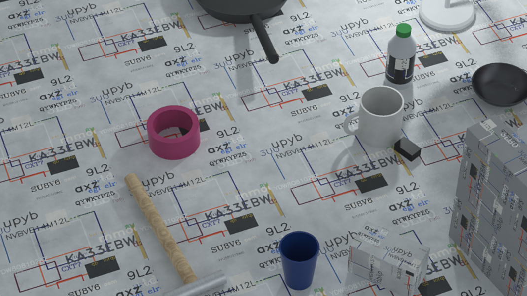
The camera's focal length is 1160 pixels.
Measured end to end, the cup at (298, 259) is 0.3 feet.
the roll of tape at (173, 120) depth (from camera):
6.5 feet
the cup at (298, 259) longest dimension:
0.3 feet
